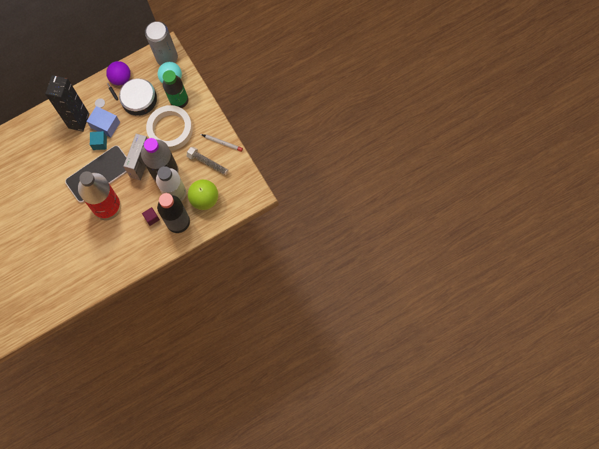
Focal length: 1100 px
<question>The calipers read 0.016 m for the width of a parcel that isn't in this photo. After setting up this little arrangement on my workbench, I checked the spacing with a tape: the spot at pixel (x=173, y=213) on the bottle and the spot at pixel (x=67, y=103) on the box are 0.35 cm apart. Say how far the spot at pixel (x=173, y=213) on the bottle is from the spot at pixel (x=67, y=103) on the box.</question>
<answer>I think there's been a mix-up: it looks like 0.35 m, not 0.35 cm.</answer>
